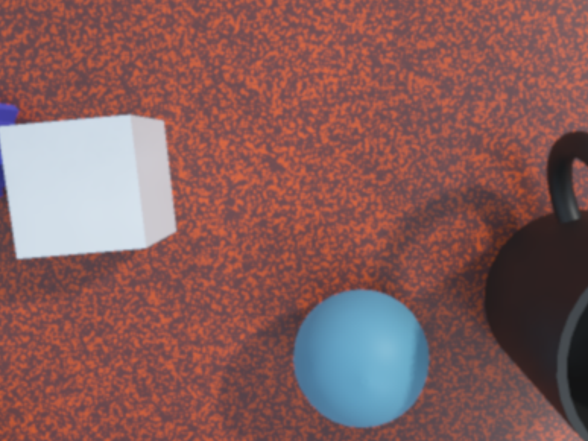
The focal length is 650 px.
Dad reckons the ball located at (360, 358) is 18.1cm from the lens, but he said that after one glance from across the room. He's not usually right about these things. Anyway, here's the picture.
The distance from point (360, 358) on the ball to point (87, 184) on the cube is 12.2cm.
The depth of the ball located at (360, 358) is 24.3cm.
